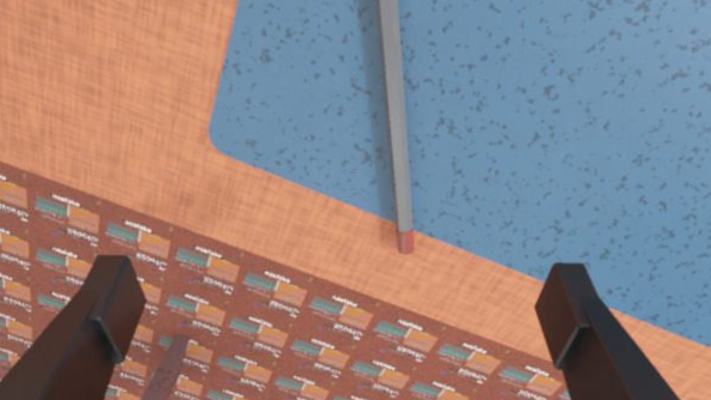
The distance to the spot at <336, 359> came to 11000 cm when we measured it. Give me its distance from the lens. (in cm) Roughly 170.3 cm. The 11000 cm figure must have the wrong number or unit.
